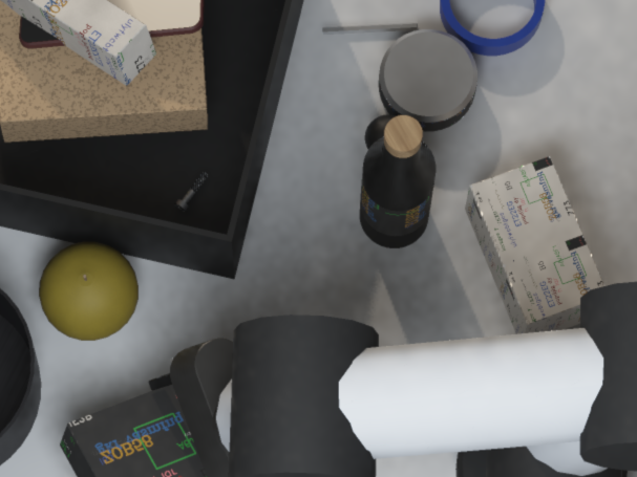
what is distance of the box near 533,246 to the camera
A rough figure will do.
That's 8 feet.

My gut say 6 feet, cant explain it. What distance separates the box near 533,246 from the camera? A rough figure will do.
Roughly 8 feet.

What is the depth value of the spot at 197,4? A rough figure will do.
8 feet from the camera.

